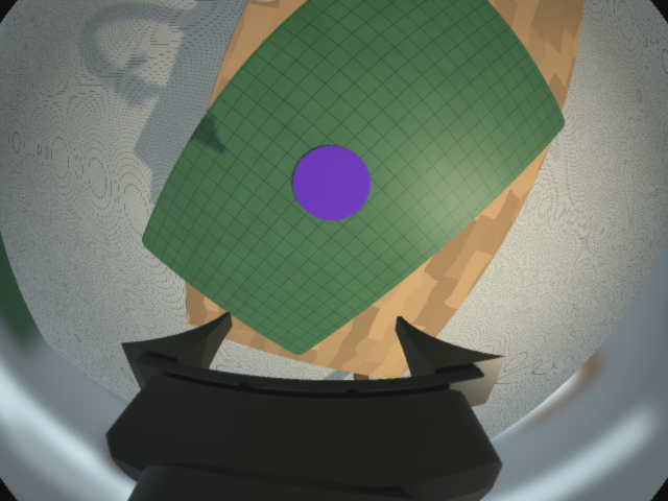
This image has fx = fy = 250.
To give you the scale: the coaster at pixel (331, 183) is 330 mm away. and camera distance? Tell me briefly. 330 mm from the camera.
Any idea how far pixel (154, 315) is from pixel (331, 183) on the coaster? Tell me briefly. Straight line: 2007 mm.
